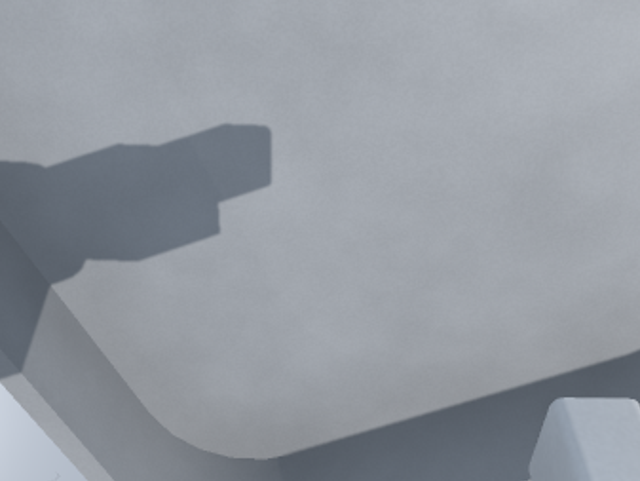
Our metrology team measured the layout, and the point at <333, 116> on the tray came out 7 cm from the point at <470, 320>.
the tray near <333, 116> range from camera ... 19 cm
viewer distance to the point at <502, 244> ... 21 cm
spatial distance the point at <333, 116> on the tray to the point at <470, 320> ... 7 cm
